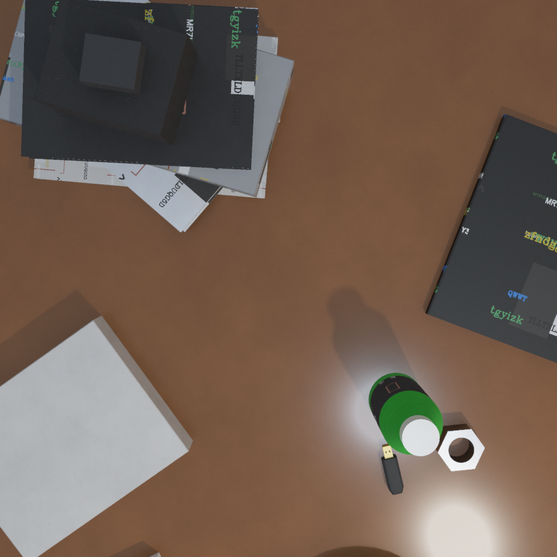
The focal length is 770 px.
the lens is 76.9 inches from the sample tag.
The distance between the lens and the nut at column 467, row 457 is 28.9 inches.
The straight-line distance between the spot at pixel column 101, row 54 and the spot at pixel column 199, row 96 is 4.2 inches.
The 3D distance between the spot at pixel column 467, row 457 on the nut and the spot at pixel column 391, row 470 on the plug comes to 2.9 inches.
